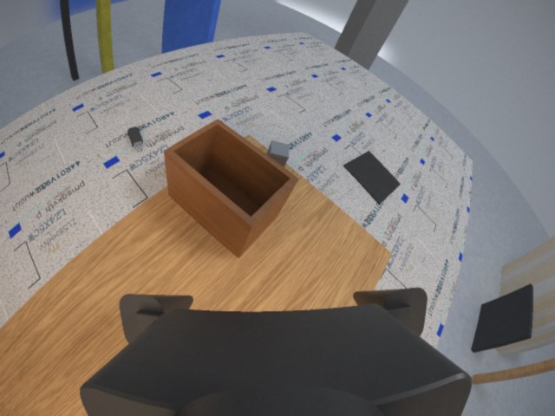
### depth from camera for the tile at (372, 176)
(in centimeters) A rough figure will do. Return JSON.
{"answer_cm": 41}

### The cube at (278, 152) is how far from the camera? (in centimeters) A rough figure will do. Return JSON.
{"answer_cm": 34}

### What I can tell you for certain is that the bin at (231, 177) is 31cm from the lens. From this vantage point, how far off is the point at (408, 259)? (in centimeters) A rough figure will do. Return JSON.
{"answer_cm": 34}

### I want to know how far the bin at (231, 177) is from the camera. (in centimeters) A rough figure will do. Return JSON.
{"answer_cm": 31}

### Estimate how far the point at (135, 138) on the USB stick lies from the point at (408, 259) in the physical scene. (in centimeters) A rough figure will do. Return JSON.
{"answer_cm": 44}

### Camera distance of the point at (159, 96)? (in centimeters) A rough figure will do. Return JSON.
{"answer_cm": 37}

